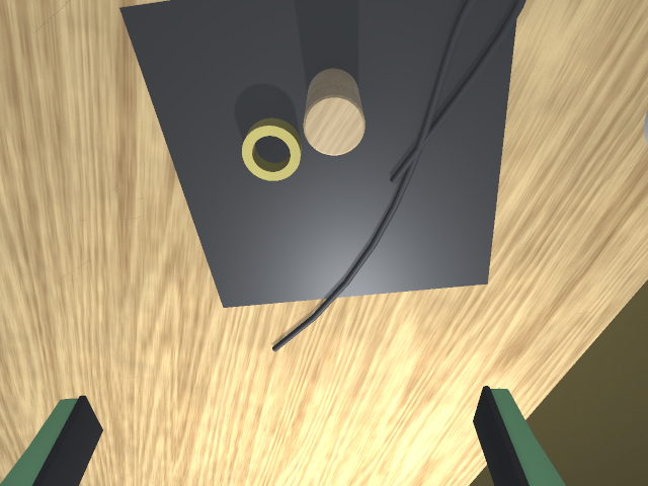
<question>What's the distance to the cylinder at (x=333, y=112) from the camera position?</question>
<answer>Approx. 28 cm</answer>
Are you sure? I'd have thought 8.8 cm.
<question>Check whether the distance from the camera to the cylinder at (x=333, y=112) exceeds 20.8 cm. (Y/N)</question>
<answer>Y</answer>
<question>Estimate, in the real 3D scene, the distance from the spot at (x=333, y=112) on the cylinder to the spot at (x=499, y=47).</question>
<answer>Approx. 15.1 cm</answer>
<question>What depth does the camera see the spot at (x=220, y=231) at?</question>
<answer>Approx. 42.5 cm</answer>
